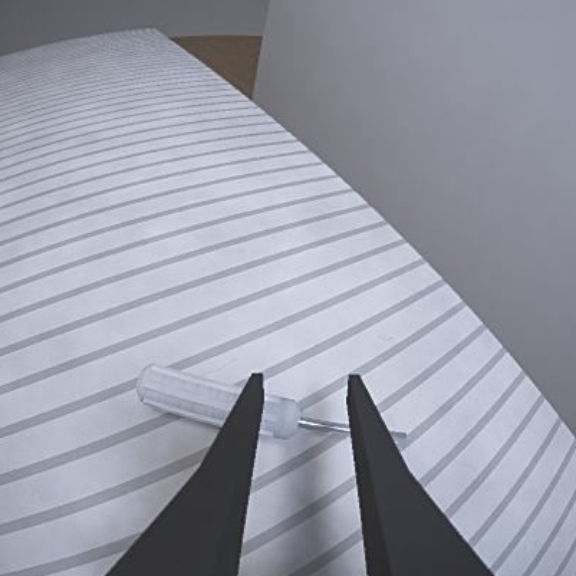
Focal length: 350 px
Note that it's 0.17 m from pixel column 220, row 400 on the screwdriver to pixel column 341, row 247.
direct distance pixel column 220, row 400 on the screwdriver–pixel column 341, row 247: 0.17 m
